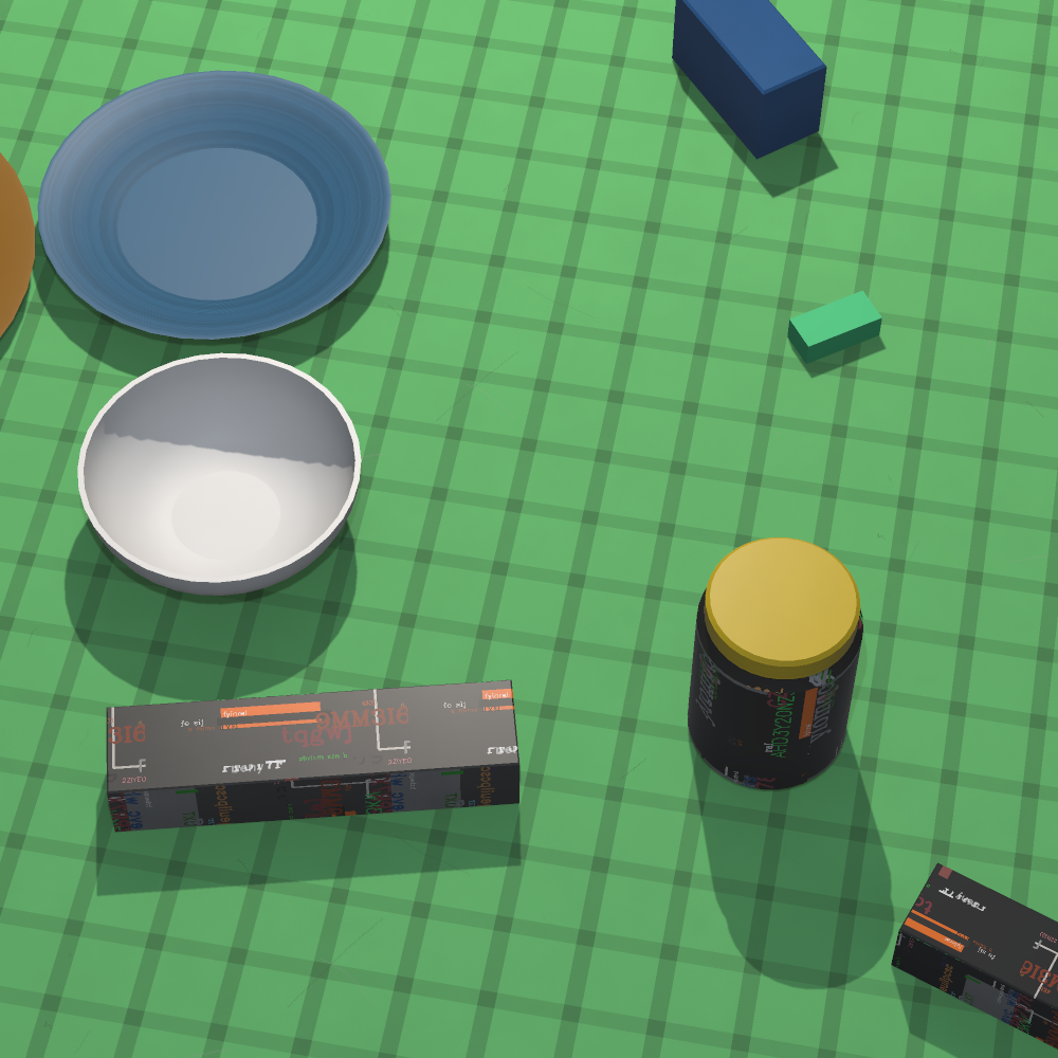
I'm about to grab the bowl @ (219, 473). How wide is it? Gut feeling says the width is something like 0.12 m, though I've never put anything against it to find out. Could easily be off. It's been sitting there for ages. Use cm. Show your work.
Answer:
Distance ≈ 156.4 cm
Edges: (78, 474), (359, 474)
Apparent size = 359 - 78 = 281 px
Focal length ≈ 3090 px
Physical size = distance * apparent size / focal length = 156.4 * 281 / 3090 = 14.2 cm
